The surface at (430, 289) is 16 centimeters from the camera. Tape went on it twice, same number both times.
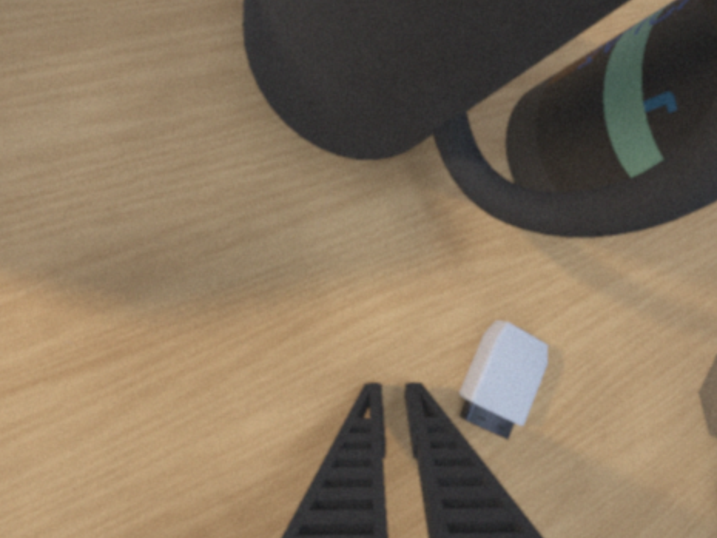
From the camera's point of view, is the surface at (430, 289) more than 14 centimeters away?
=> yes
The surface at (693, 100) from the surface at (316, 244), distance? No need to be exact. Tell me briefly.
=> 12 centimeters
